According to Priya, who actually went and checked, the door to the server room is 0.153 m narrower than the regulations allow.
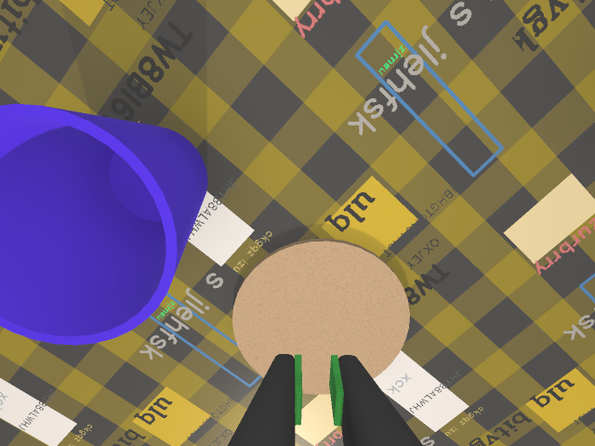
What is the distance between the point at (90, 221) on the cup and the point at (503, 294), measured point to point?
The straight-line distance between the point at (90, 221) on the cup and the point at (503, 294) is 0.206 m.
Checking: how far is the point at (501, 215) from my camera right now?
The camera sees the point at (501, 215) at a depth of 0.184 m.
